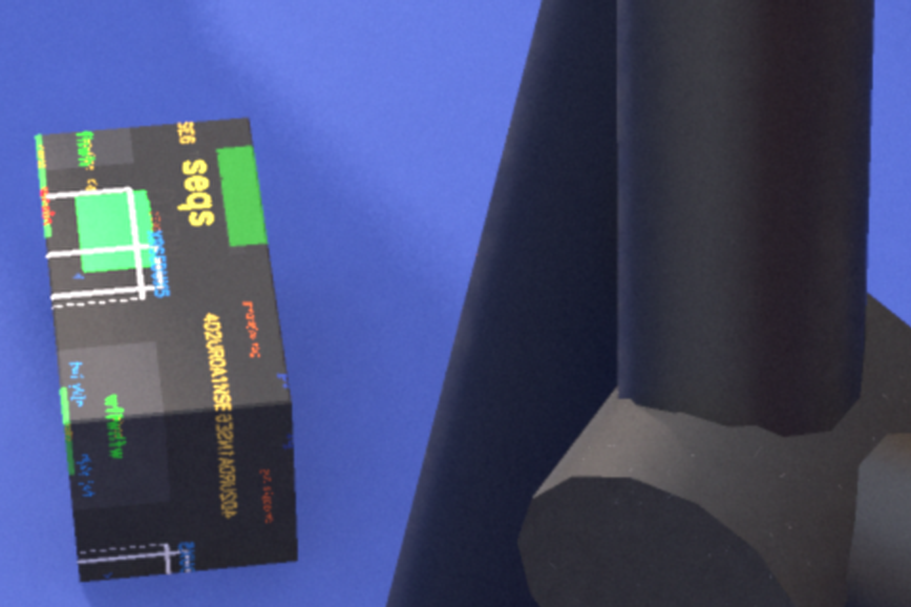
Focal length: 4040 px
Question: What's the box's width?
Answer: Approximately 0.07 metres.

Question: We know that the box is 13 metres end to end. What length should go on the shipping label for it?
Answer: That 13 metres doesn't fit this picture. I'd estimate 0.15 metres.

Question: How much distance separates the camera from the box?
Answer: Approximately 1.26 metres.

